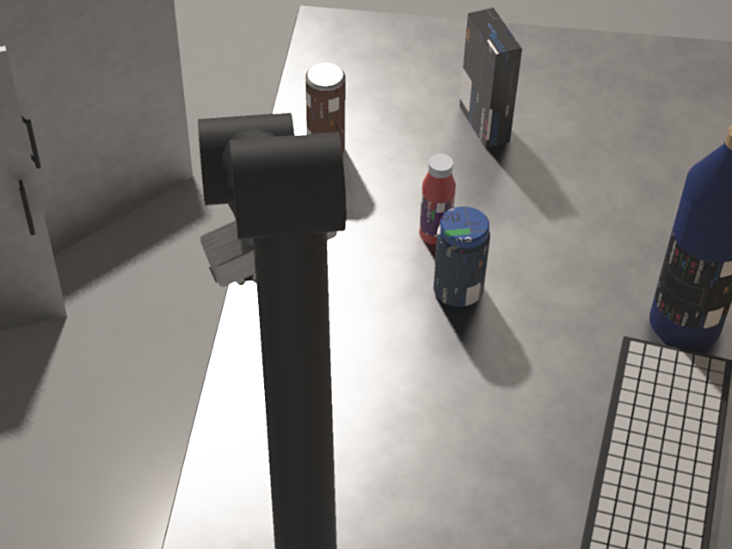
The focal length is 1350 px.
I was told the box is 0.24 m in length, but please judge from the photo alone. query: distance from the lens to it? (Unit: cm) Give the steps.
Real span: about 18.4 cm
Opposite edges: (484, 146), (496, 12)
Apparent span = sqrt((496 - 484)^2 + (146 - 12)^2) = 135 px
Depth = focal length * real span / apparent span = 1350 * 18.4 / 135 = 184.0 cm
